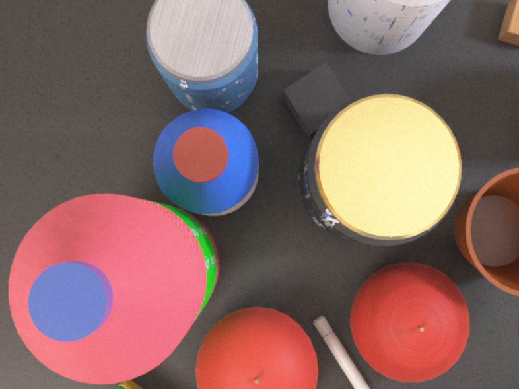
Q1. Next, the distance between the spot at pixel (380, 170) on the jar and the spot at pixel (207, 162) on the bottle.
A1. about 98 millimetres

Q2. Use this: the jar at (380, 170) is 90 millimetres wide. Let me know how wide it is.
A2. 90 millimetres

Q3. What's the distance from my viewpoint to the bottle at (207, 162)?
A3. about 497 millimetres

